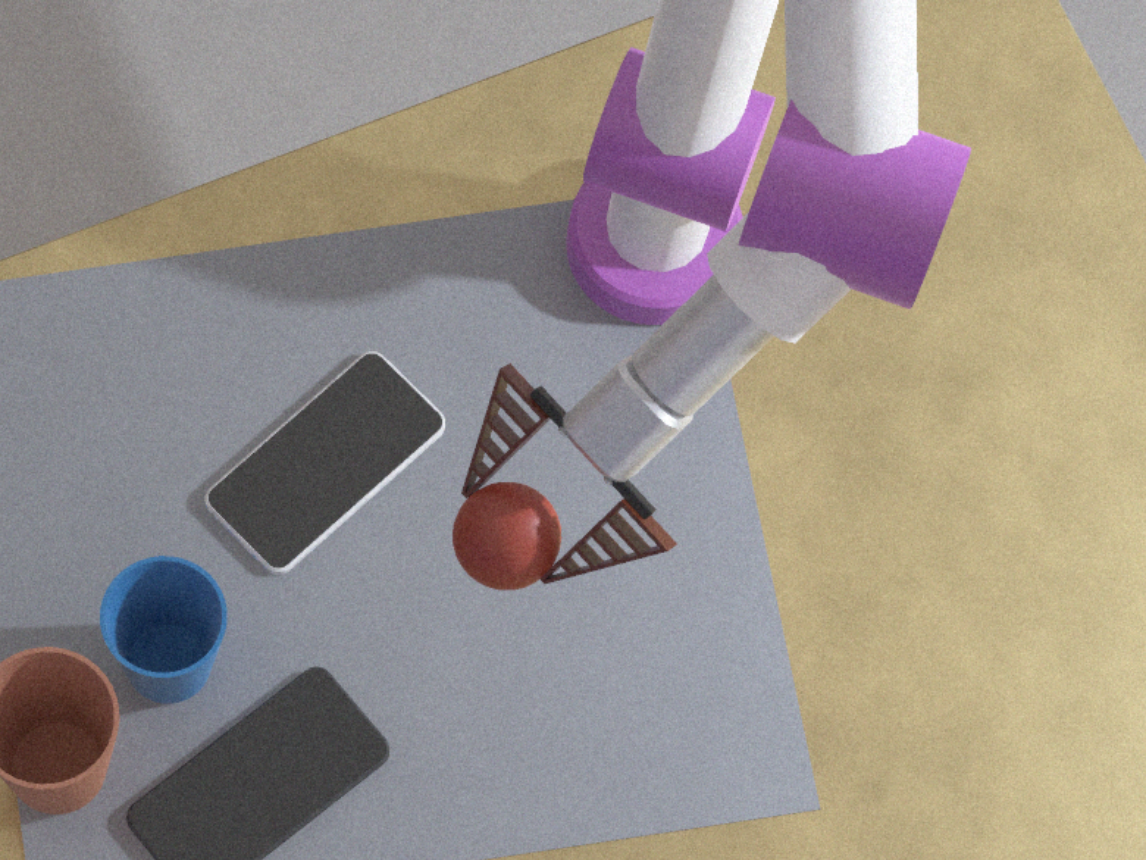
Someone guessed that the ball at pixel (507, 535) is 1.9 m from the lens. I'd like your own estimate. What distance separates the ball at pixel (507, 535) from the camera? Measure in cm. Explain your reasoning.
True size ~ 5.5 cm
Endpoints: (453, 536), (560, 536)
Size in the image = 560 - 453 = 107 px
Focal length ~ 3430 px
Distance = focal length * true size / size in the image = 3430 * 5.5 / 107 = 176.3 cm
